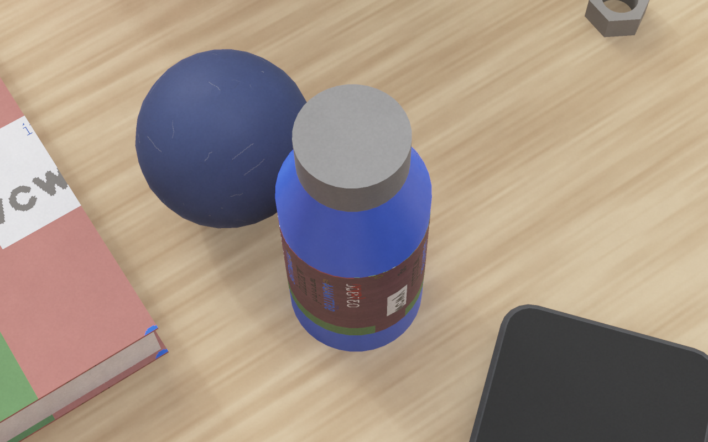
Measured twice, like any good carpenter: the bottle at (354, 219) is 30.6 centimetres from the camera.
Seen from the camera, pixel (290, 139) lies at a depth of 36 centimetres.
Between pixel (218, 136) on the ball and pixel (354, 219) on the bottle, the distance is 6.4 centimetres.
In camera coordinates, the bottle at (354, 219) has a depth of 30.6 centimetres.
